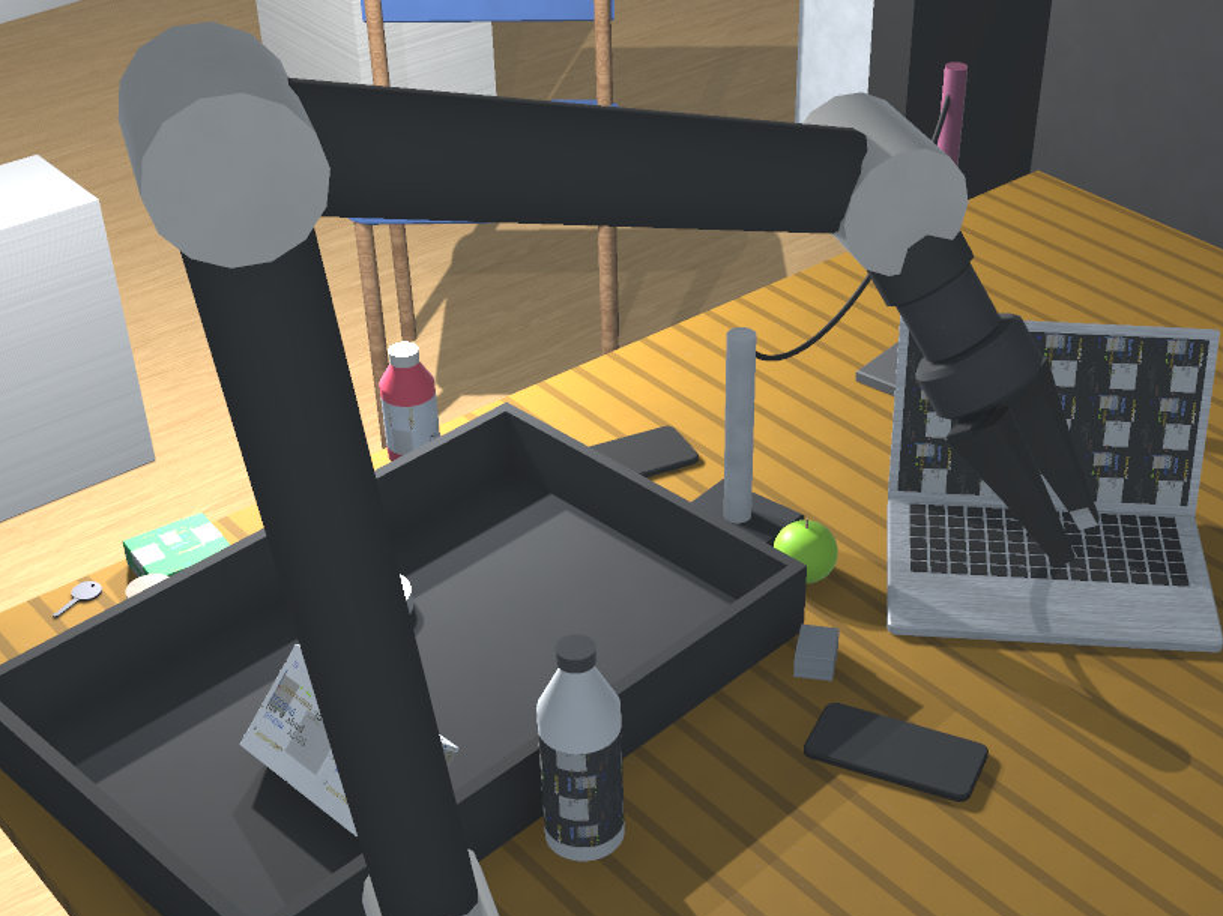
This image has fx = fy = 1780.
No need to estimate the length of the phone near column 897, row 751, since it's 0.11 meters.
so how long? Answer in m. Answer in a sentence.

It's 0.11 meters long.

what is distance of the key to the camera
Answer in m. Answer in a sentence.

It's 1.27 meters away.

